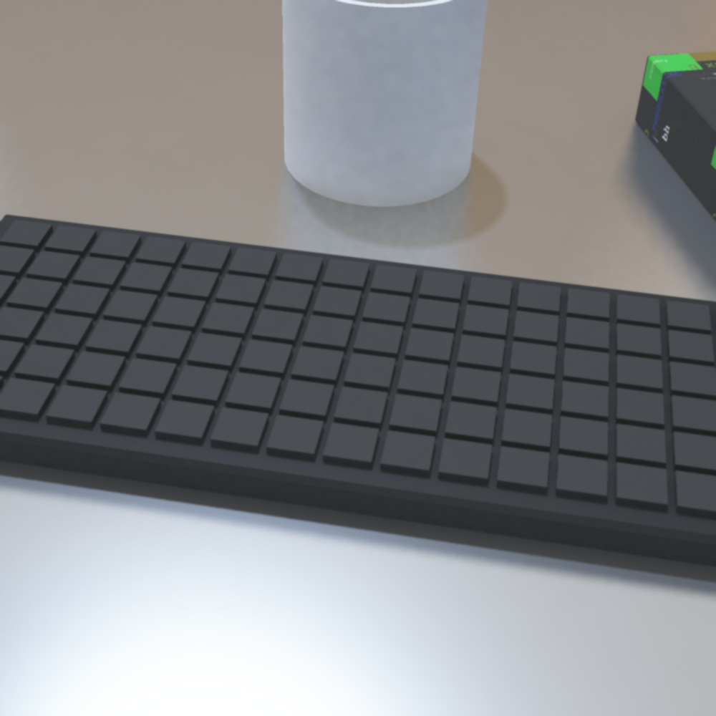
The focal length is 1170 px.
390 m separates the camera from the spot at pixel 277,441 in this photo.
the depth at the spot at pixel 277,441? It looks closer to 386 mm, so I'd double-check that 390 m.
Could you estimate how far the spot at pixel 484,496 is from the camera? 373 mm or so.
